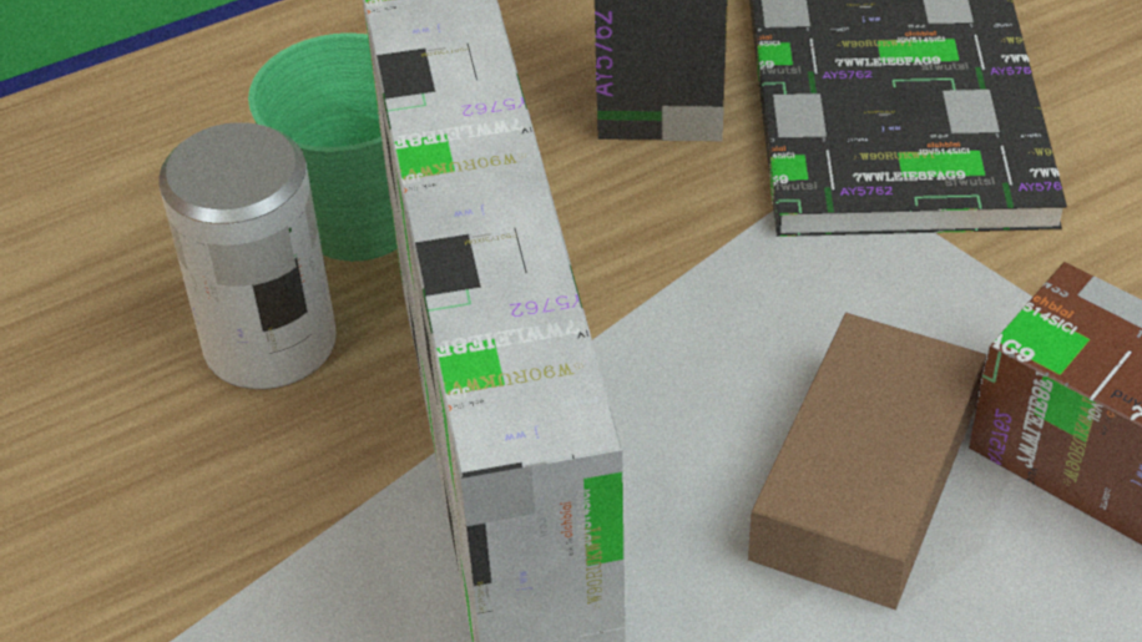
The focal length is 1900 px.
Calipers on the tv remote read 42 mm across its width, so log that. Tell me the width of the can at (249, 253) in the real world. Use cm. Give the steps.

Depth ~ 87.9 cm
Opposite edges: (182, 273), (318, 238)
Apparent span = sqrt((318 - 182)**2 + (273 - 238)**2) = 140 px
Real span = depth * apparent span / focal length = 87.9 * 140 / 1900 = 6.5 cm
